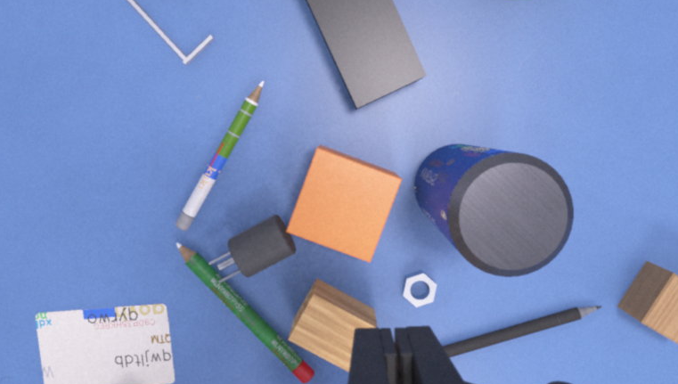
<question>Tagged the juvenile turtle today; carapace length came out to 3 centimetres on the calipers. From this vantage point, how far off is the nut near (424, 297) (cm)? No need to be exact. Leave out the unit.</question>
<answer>39</answer>
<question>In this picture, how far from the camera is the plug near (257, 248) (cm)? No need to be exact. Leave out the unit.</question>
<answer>37</answer>
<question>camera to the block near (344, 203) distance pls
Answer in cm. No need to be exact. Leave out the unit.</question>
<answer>34</answer>
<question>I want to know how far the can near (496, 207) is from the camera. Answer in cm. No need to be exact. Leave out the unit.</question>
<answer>25</answer>
